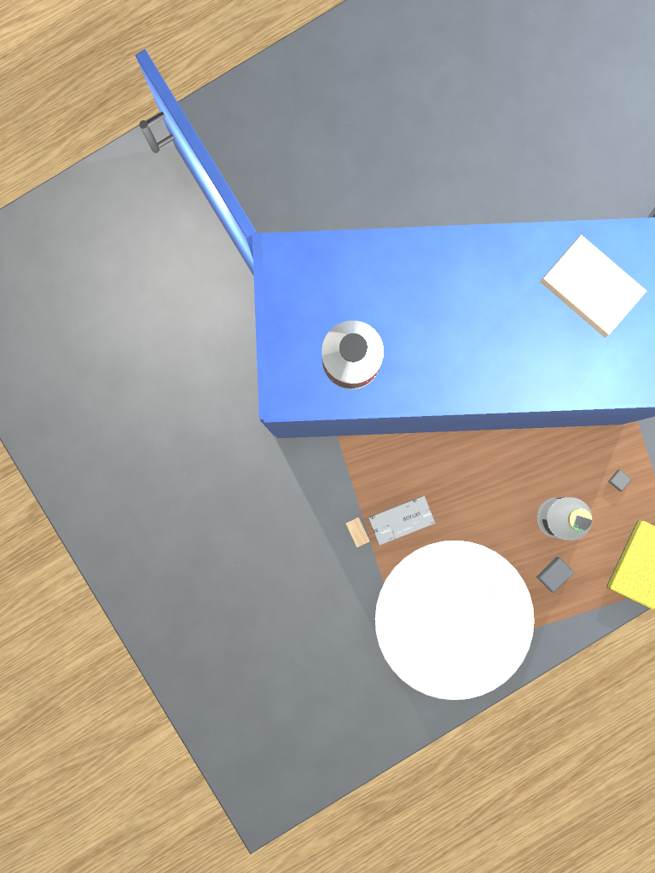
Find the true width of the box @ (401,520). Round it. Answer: around 4cm
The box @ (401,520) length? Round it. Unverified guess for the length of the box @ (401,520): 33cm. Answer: around 9cm
